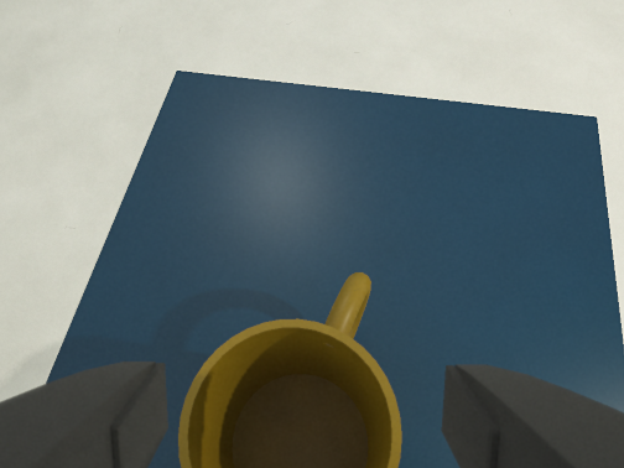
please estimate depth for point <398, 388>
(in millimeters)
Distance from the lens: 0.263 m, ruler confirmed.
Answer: 263mm.
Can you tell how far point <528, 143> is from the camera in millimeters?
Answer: 342mm.
